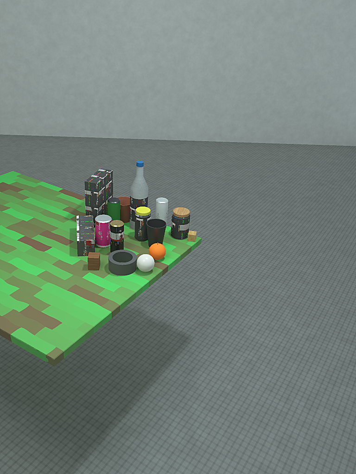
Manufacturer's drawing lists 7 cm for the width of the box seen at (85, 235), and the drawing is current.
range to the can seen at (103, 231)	196 cm
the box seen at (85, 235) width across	7 cm
